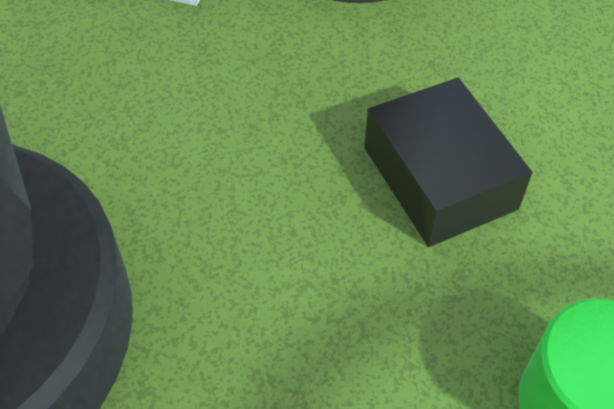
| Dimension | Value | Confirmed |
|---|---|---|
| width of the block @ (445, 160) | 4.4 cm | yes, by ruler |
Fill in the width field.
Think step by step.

True span = 4.4 cm (from the question)
So the width is 4.4 cm.
